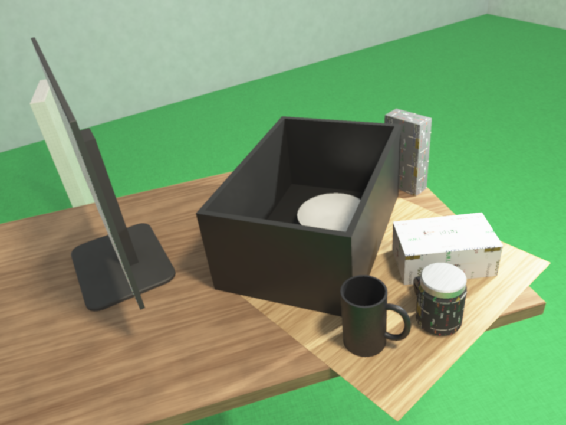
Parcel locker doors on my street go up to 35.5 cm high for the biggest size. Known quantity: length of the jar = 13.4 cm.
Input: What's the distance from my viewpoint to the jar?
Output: 88.2 cm
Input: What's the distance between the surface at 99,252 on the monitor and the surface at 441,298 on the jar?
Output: 83.3 cm
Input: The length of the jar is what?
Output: 13.4 cm
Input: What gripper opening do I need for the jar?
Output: 8.5 cm
